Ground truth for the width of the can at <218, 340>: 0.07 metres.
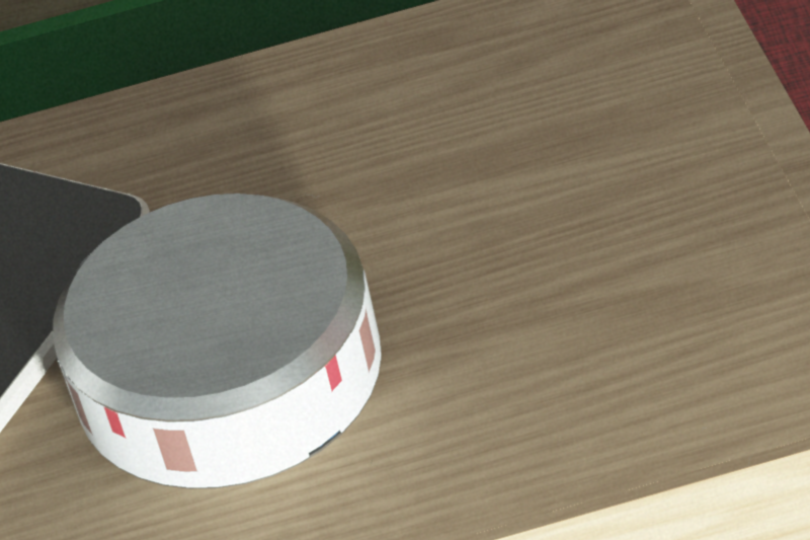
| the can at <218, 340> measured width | 0.07 metres |
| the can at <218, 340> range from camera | 0.55 metres |
